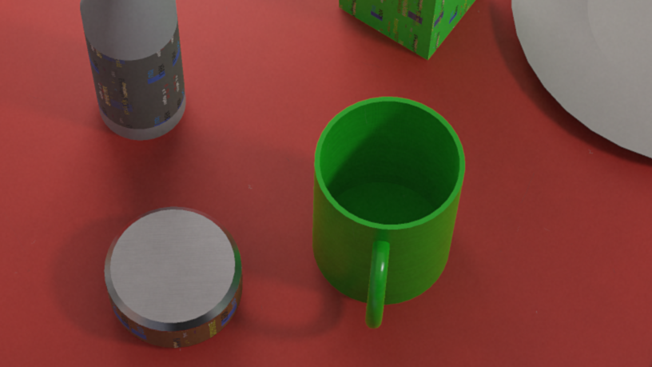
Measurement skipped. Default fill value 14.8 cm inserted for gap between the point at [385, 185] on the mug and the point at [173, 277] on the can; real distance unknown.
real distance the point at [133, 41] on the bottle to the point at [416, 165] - 19.6 cm
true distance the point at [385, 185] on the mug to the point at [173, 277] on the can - 15.8 cm
